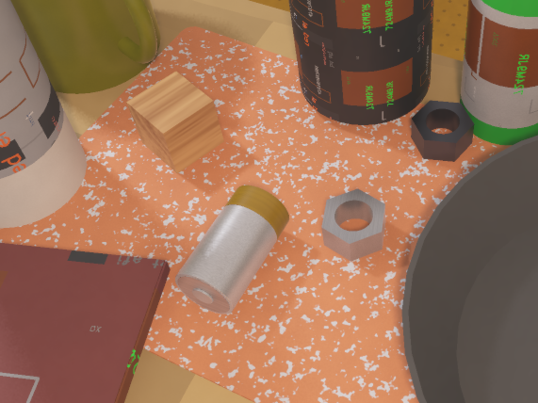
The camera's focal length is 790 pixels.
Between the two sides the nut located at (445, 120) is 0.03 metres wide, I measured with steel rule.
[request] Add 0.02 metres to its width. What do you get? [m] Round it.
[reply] 0.05
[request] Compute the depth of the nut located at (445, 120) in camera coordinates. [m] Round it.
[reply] 0.4
